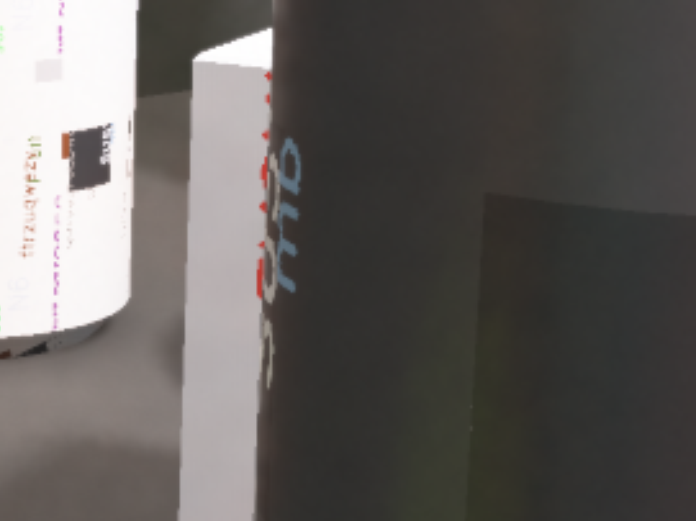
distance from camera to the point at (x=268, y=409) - 9.4 inches.
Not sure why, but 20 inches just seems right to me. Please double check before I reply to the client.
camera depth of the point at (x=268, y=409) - 9.4 inches.
